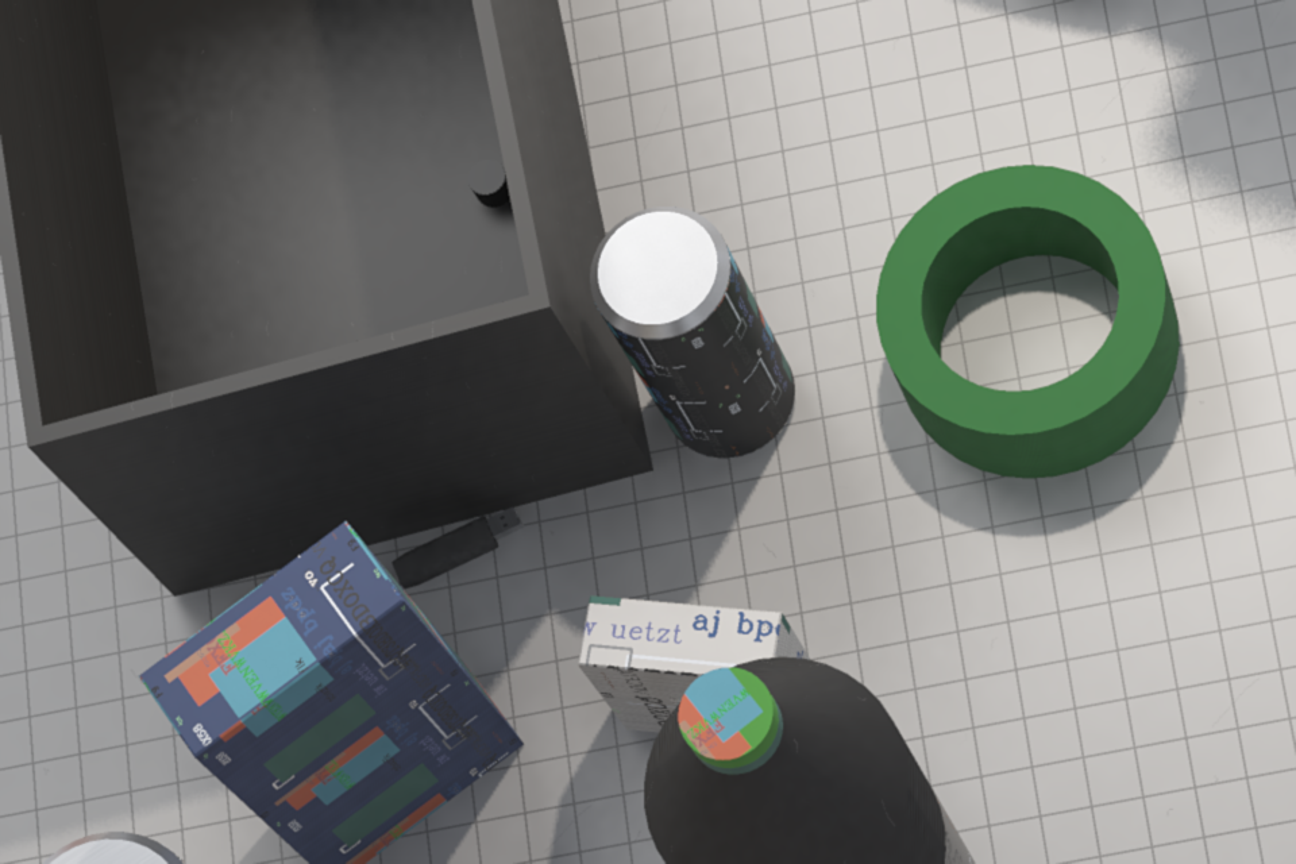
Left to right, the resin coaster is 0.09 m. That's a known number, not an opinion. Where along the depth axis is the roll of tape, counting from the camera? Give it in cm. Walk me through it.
Physical size ≈ 10.9 cm
Opposite edges: (896, 377), (1162, 266)
Size in pixels = sqrt((1162 - 896)^2 + (377 - 266)^2) = 288 px
Focal length ≈ 4480 px
Depth = focal length * physical size / size in pixels = 4480 * 10.9 / 288 = 169.6 cm
